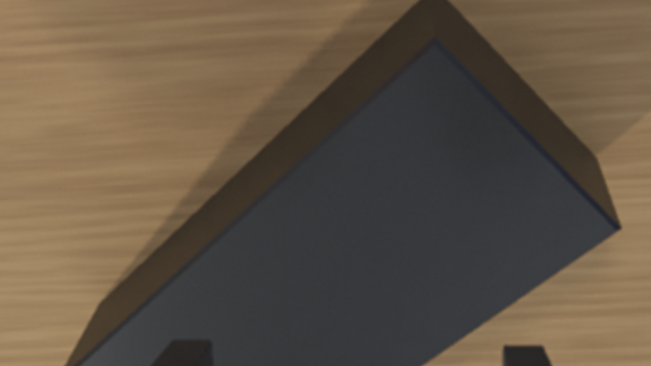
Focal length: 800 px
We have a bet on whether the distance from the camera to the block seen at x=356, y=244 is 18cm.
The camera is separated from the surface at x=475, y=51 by 15.2cm.
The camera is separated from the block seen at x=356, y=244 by 15.9cm.
